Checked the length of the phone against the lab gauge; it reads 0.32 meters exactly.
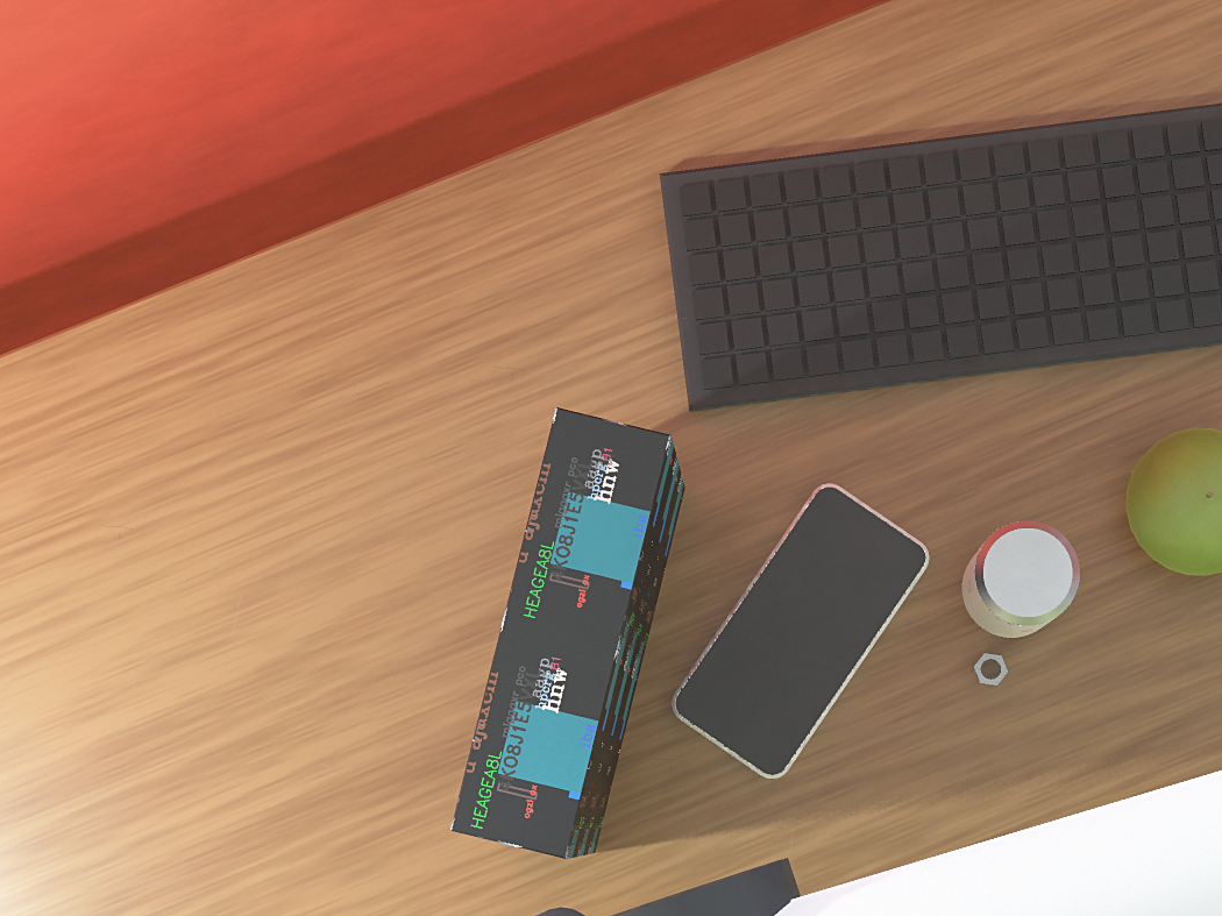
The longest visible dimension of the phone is 0.32 meters.
